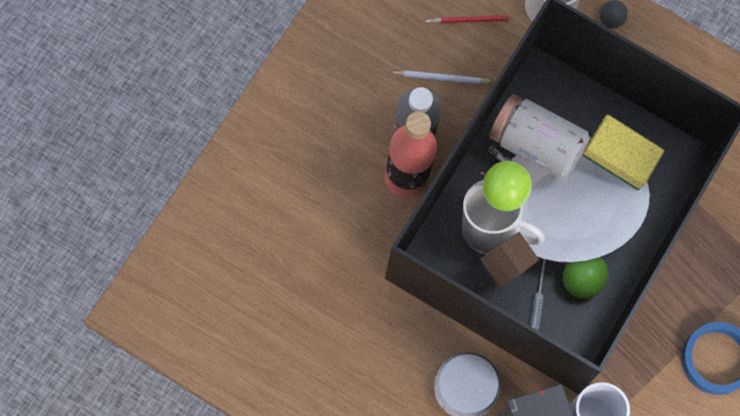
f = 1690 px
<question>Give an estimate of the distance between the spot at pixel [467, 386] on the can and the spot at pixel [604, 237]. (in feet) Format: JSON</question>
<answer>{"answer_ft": 0.9}</answer>
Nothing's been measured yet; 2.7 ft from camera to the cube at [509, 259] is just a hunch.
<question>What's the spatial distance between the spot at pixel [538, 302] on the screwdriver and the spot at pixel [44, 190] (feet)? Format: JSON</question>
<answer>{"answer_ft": 4.1}</answer>
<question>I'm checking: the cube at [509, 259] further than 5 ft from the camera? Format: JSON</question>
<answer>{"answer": true}</answer>
